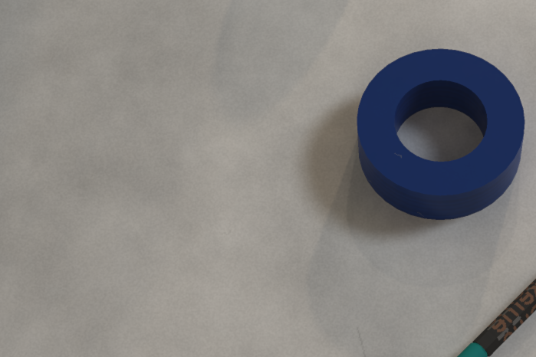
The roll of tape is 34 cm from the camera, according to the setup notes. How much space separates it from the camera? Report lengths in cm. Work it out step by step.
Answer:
Distance from the camera ≈ 34.0 cm (given)
No estimate is needed, so the answer is 34.0 cm.
